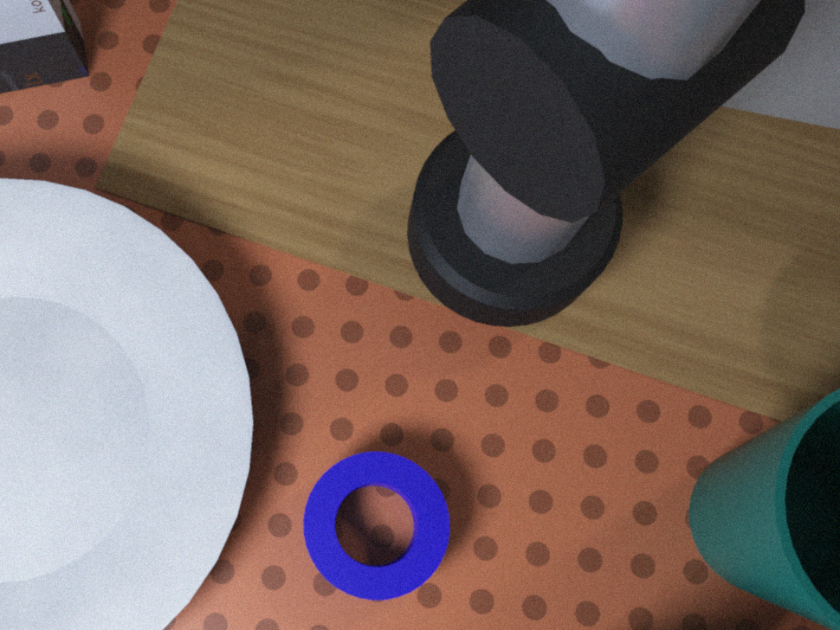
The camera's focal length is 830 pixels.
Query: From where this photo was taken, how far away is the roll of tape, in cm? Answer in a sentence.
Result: The camera is 31.7 cm from the roll of tape.
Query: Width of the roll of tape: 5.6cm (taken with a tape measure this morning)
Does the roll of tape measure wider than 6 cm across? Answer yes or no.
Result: no
